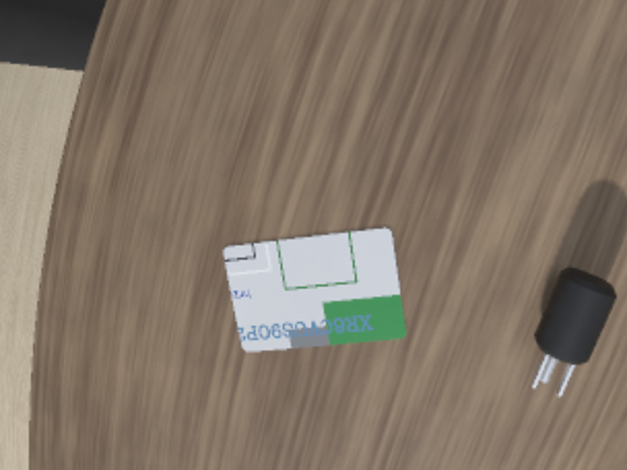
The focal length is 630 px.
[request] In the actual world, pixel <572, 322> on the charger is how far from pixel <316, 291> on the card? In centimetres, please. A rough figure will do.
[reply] About 12 centimeters.
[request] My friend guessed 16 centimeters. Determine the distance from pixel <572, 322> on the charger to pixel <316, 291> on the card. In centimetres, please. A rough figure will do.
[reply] About 12 centimeters.
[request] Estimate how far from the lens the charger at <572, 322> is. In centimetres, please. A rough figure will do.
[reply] About 25 centimeters.
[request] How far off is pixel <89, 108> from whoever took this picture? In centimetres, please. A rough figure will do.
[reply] About 32 centimeters.
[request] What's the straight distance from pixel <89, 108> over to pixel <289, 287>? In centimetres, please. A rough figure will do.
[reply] About 15 centimeters.
